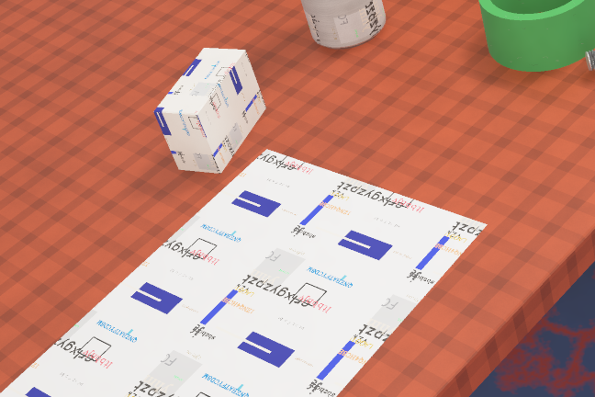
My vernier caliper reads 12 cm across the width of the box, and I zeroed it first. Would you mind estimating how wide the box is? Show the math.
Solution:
True size ≈ 12.0 cm (given)
So the width is 12.0 cm.
